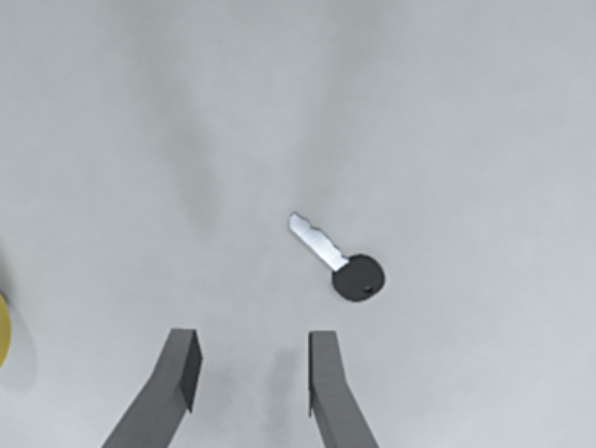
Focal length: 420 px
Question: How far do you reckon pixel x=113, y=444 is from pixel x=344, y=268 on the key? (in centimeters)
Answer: About 10.6 cm.

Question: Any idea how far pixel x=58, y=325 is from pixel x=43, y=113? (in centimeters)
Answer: About 10.8 cm.

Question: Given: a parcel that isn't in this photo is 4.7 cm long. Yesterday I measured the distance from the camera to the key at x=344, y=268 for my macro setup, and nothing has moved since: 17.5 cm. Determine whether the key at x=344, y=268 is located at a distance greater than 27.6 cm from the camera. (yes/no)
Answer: No.

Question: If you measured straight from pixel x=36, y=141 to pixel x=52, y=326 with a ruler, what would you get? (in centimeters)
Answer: About 10.5 cm.

